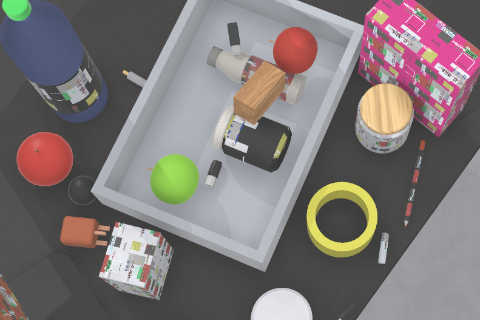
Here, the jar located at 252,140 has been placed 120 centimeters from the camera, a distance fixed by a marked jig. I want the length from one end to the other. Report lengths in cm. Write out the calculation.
Distance from the camera = 120.0 cm, as given
Opposite edges: (217, 124), (285, 152)
Apparent span = sqrt((285 - 217)**2 + (152 - 124)**2) = 74 px
Focal length ~ 900 px
Physical span = distance from the camera * apparent span / focal length = 120.0 * 74 / 900 = 9.9 cm
